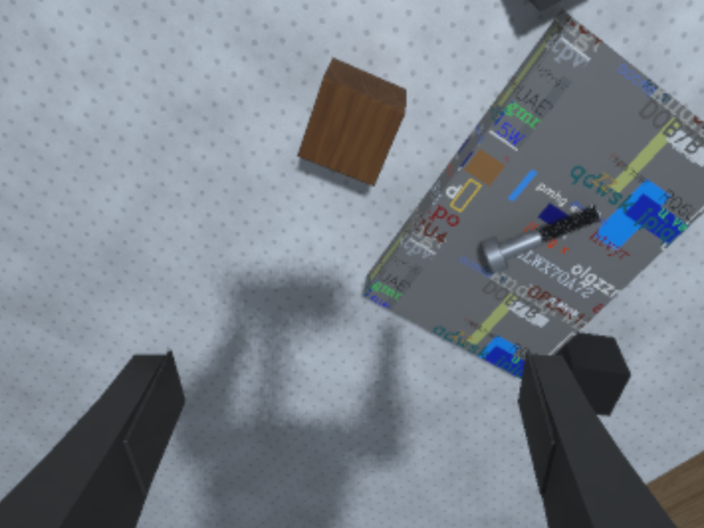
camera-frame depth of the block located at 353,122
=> 12.8 inches
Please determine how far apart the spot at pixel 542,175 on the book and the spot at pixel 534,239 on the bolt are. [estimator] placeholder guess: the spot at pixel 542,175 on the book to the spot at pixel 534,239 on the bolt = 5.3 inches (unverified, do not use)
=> 1.5 inches
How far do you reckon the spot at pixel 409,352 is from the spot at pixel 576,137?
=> 8.4 inches
